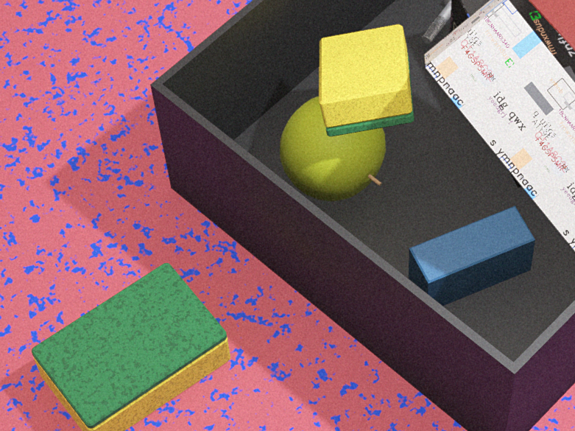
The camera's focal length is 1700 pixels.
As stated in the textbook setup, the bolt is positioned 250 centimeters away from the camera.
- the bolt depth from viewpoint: 250 centimeters
